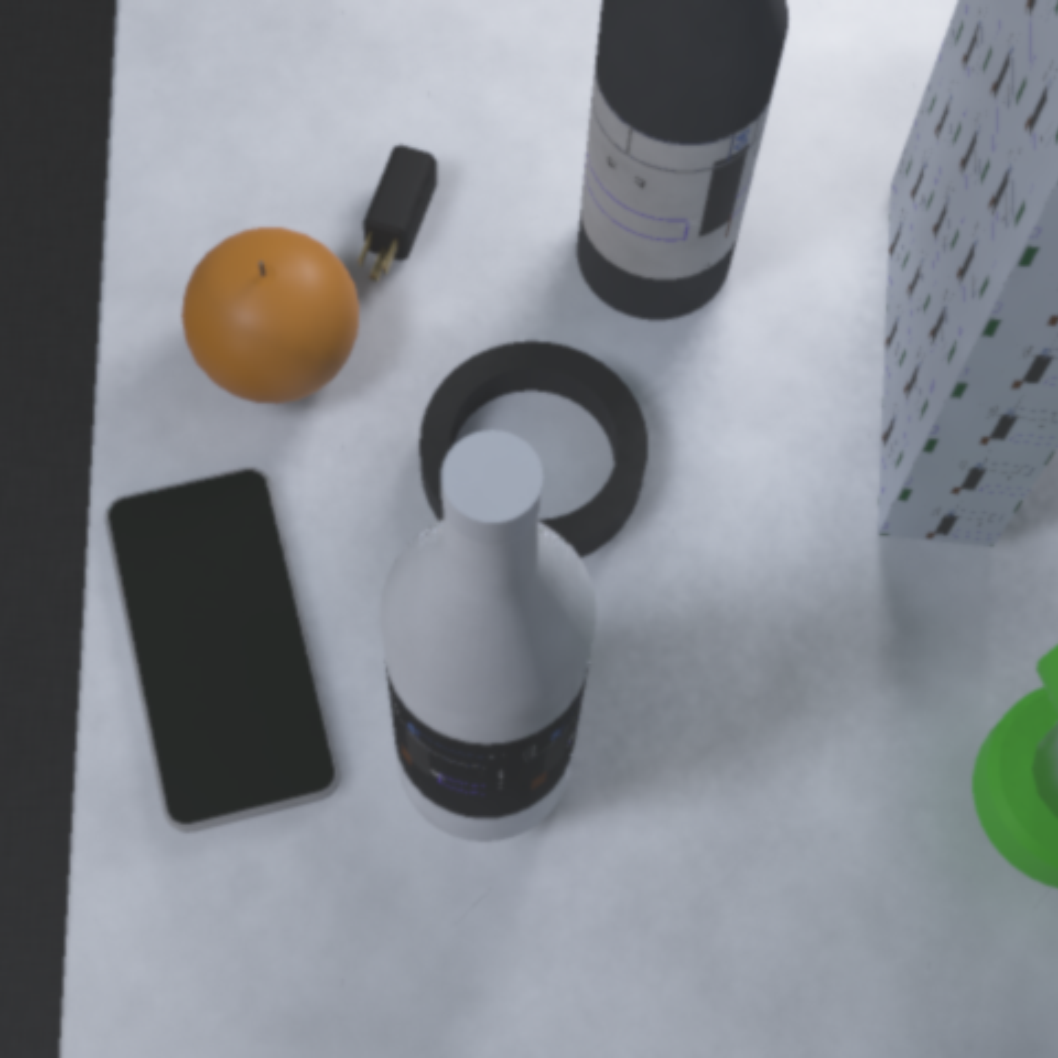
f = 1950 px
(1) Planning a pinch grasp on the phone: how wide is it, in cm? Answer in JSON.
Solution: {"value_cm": 7.6}
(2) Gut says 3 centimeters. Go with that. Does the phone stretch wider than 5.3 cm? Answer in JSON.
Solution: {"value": true}
